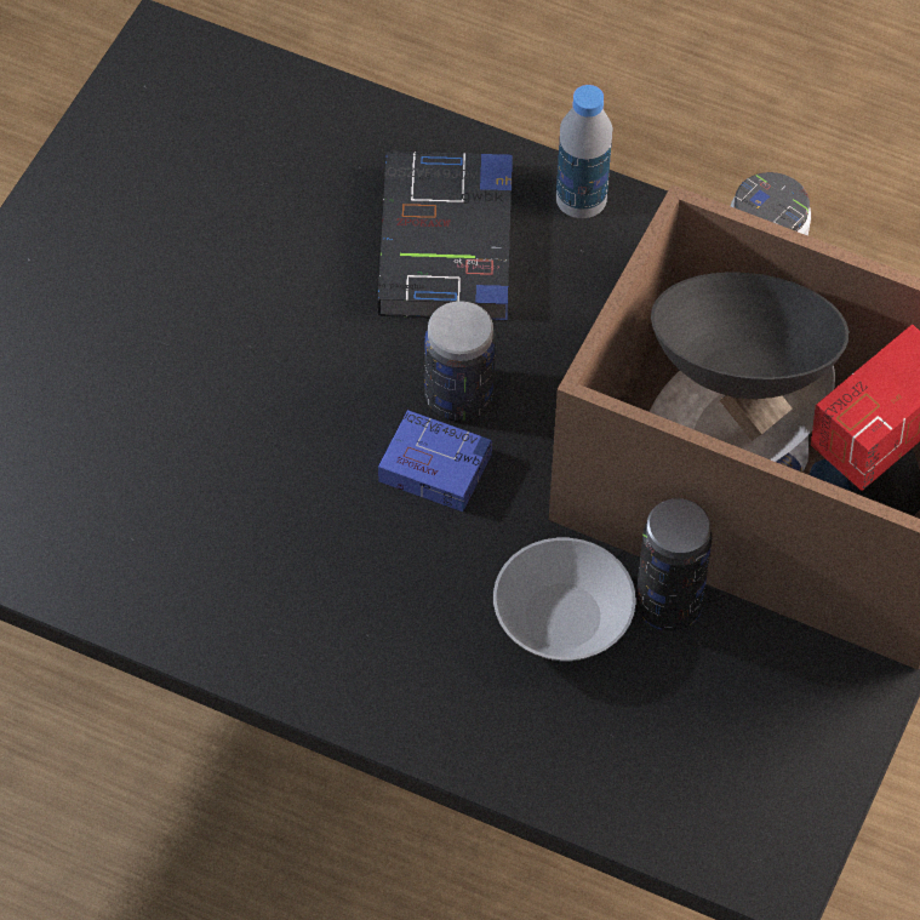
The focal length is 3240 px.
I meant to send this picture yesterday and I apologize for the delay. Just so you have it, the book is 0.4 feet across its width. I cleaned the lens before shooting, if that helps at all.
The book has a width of 0.4 feet.
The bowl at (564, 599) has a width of 0.4 feet.
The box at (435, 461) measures 0.3 feet across.
